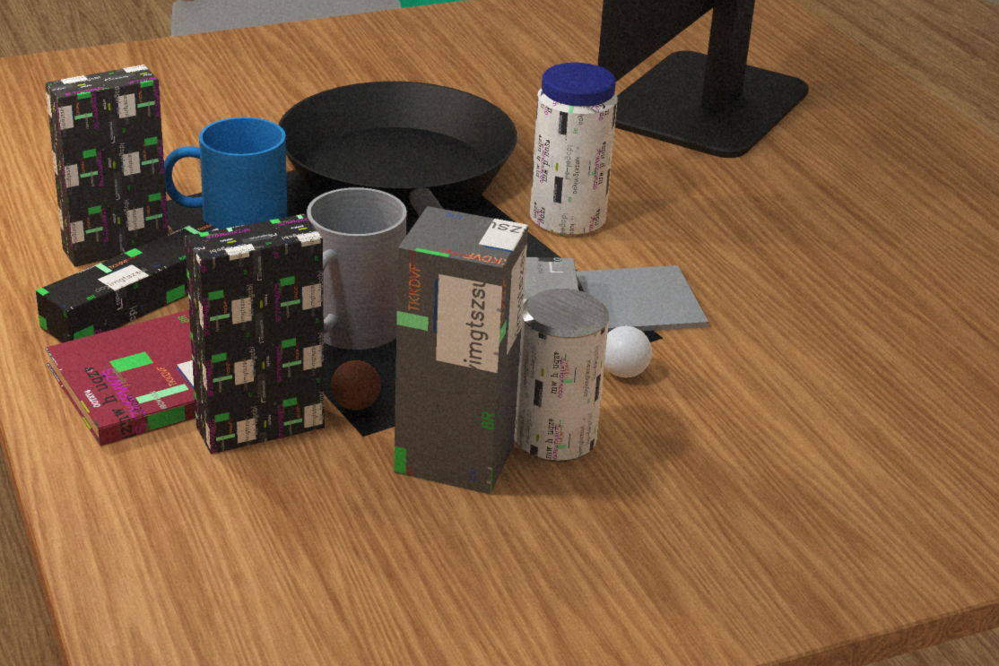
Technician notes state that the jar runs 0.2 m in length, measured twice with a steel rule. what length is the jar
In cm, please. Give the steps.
True span = 20.0 cm (as stated)
No estimate is needed, so the answer is 20.0 cm.
